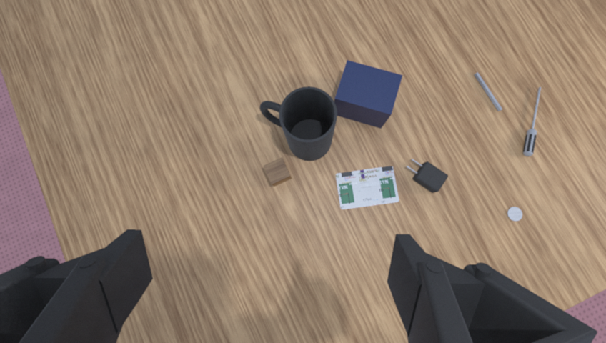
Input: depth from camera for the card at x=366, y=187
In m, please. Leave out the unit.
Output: 0.439
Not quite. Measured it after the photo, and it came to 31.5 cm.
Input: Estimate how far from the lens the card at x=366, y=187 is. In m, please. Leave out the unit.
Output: 0.315
